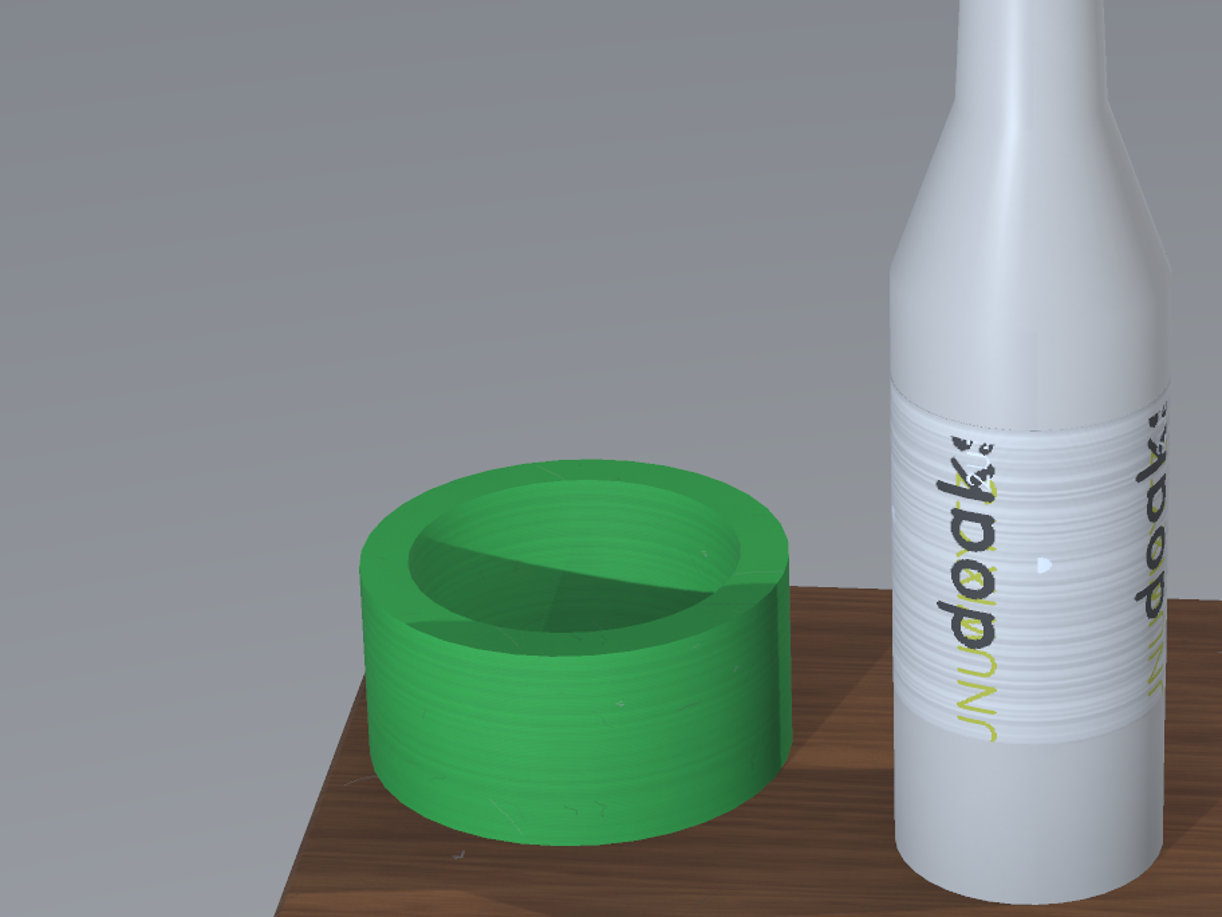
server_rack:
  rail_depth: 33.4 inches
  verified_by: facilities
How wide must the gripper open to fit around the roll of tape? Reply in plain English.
3.8 inches wide.
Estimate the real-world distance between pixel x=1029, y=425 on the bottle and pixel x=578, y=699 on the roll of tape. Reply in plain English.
About 5.1 inches apart.
